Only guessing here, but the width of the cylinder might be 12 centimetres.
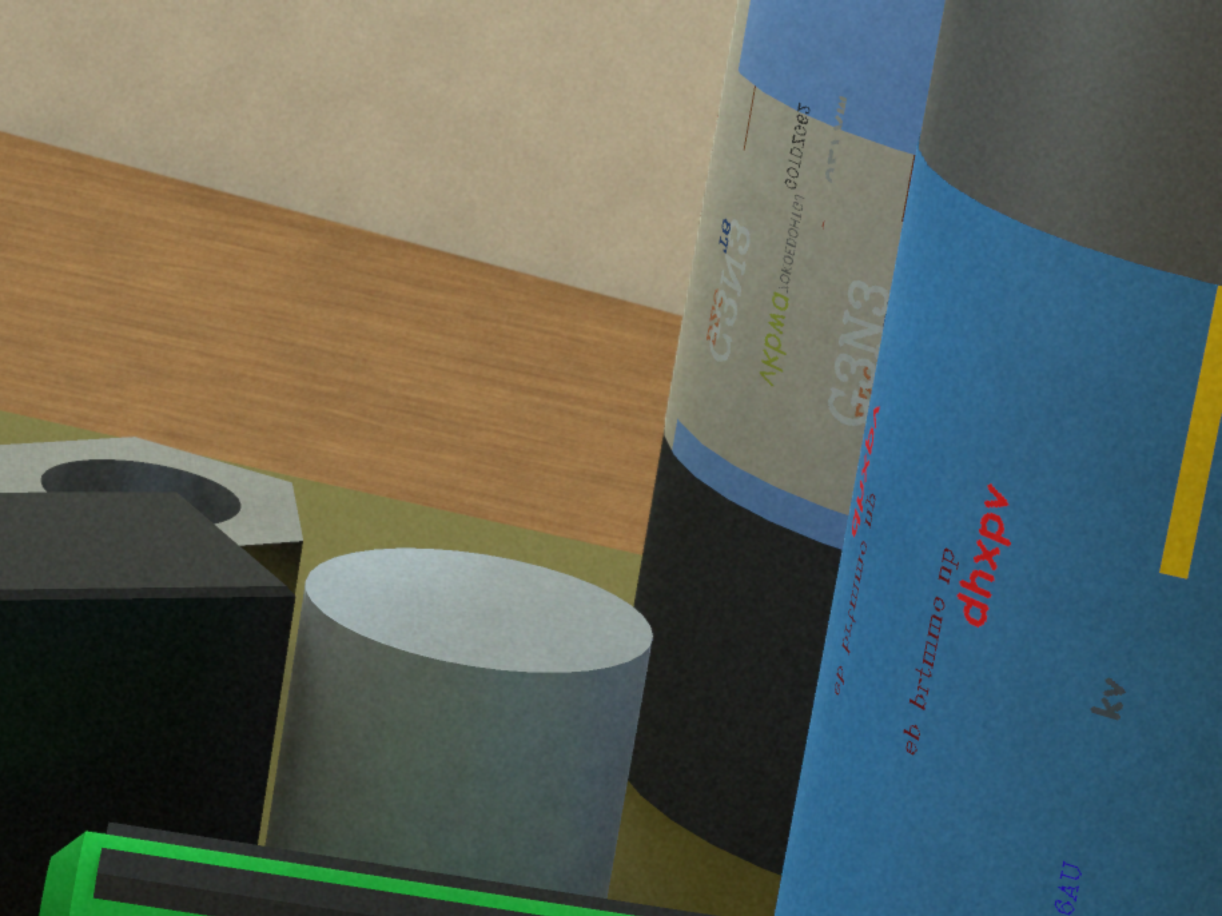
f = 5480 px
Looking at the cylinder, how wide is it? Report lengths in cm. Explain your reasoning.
Depth ≈ 57.2 cm
Edge pixels: (290, 687), (633, 740)
Apparent size = √((633 - 290)² + (740 - 687)²) = 347 px
Physical size = depth · apparent size / focal length = 57.2 · 347 / 5480 = 3.6 cm
